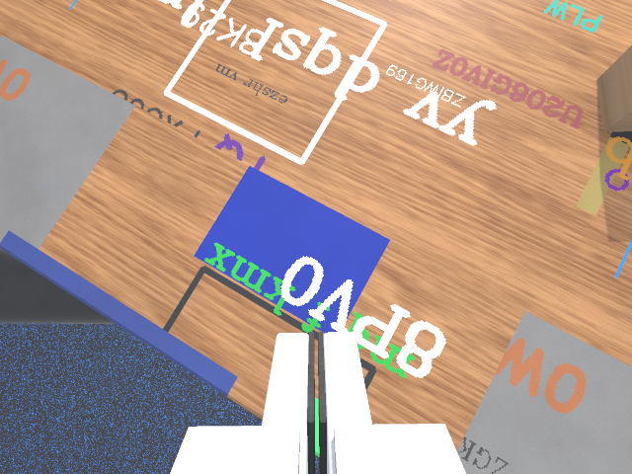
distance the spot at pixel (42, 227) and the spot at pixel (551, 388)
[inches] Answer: I get 10.6 inches.
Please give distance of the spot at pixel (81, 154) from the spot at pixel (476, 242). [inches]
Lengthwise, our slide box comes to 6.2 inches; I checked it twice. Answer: The distance is about 8.6 inches.
